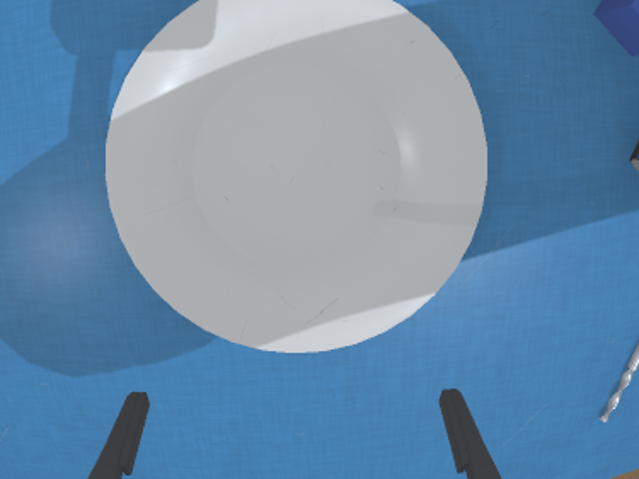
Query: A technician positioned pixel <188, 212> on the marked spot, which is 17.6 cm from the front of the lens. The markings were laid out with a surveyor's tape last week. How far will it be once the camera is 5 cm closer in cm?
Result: 12.6
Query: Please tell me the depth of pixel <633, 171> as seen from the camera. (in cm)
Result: 18.8
